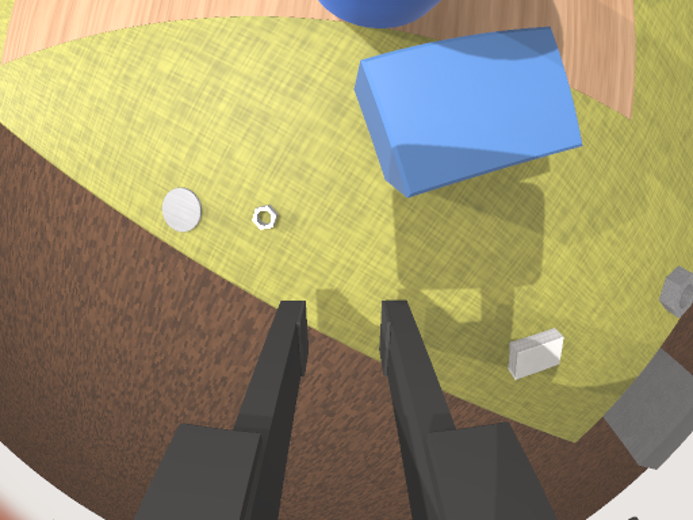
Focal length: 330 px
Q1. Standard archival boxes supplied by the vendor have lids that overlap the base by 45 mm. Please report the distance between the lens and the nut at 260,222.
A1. 142 mm

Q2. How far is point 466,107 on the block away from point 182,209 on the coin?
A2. 127 mm

